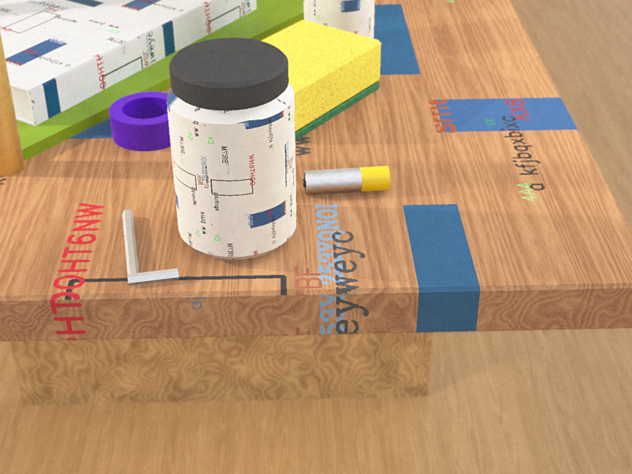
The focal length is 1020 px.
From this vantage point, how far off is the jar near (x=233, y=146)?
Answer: Close to 50.4 centimeters.
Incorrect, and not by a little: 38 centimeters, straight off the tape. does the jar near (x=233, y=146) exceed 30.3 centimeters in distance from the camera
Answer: yes
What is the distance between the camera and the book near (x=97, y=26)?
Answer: 55.8 centimeters.
